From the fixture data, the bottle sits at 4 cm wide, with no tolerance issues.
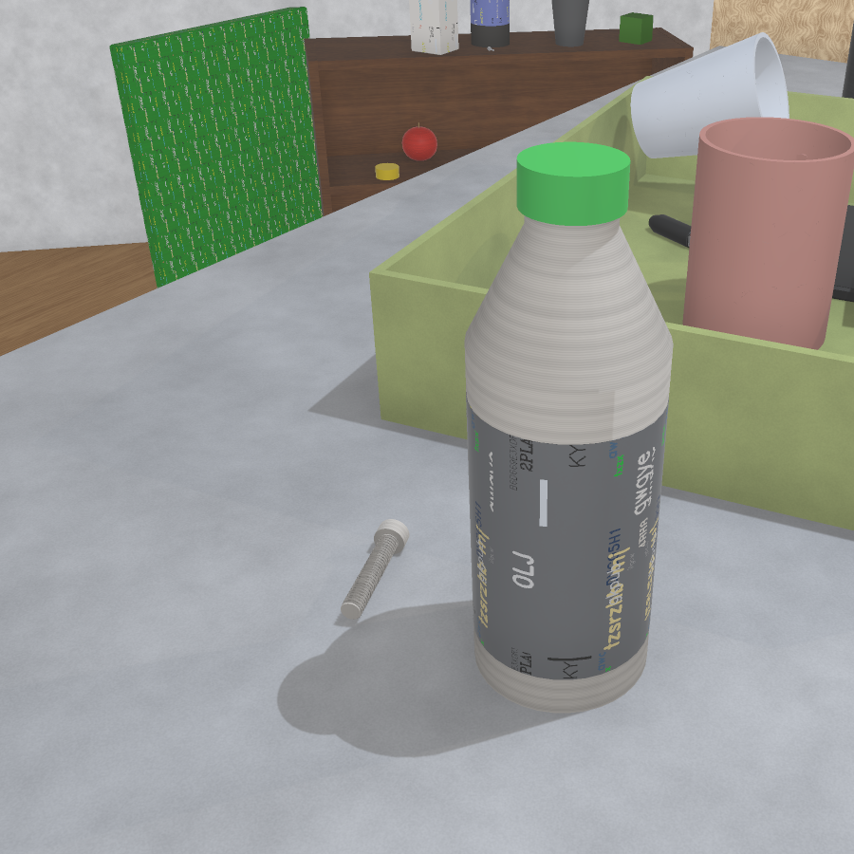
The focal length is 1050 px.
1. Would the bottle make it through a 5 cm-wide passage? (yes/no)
yes
